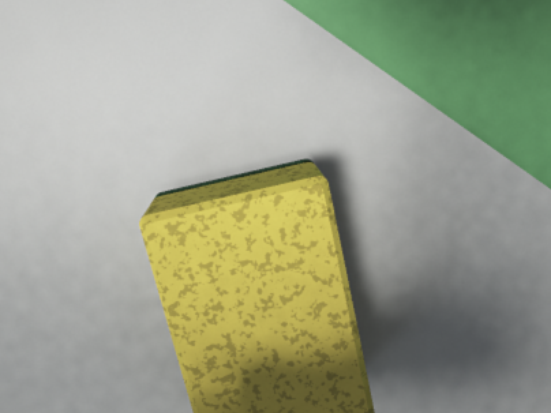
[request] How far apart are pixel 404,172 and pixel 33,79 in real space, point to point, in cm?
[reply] 12.9 cm
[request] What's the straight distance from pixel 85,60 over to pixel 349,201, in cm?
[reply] 10.1 cm
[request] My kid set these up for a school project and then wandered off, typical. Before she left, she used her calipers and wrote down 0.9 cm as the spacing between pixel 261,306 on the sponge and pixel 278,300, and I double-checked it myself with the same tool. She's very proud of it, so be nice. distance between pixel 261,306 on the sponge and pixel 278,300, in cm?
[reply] 0.9 cm
